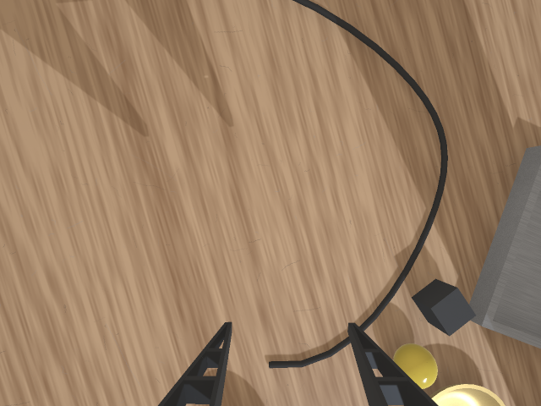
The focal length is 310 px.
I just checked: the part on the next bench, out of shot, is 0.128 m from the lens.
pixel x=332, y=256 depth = 0.233 m
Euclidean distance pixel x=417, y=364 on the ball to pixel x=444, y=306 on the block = 0.044 m
